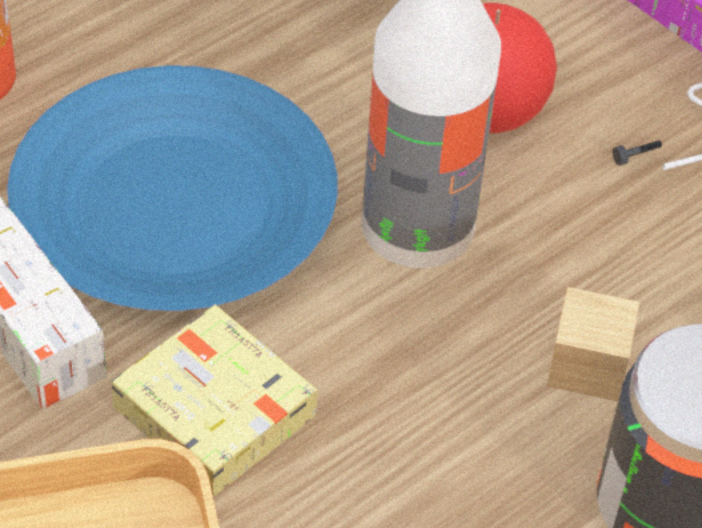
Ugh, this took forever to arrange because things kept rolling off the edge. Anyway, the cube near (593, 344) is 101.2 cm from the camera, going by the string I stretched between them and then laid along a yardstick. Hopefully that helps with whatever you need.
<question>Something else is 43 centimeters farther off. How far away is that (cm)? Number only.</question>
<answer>144.2</answer>
